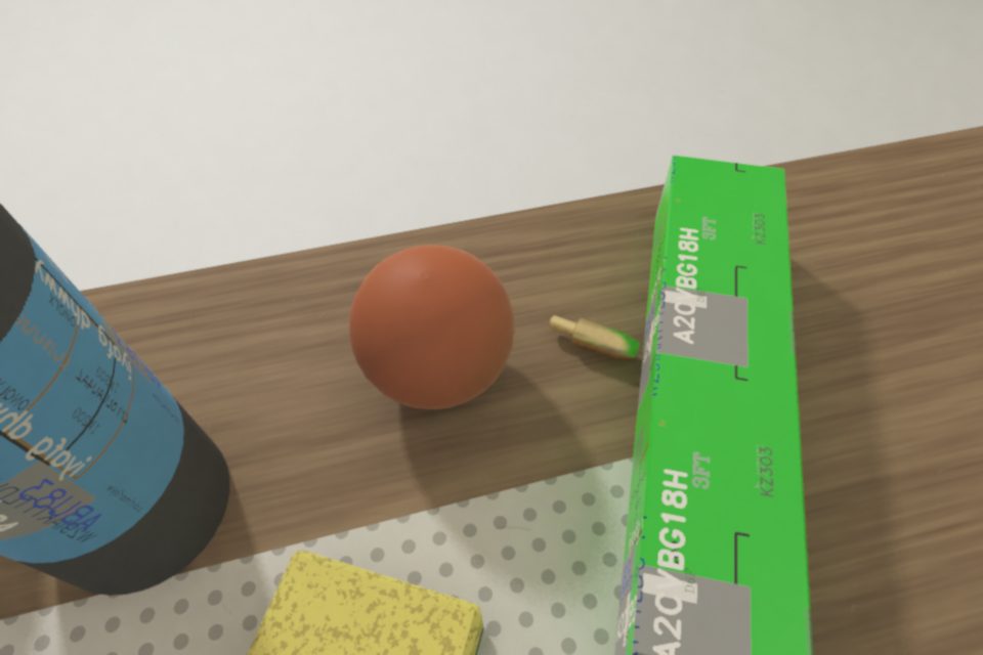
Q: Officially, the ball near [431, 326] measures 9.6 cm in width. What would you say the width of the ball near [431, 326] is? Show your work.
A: True size ~ 9.6 cm, as given
There's nothing to calculate: the width is 9.6 cm.
